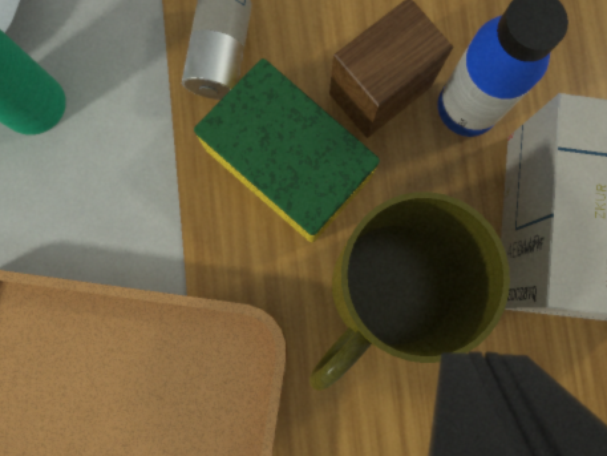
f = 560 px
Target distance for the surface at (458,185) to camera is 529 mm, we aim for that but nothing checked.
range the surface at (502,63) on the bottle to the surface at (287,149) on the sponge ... 125 mm
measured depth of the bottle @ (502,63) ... 277 mm
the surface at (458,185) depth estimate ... 363 mm
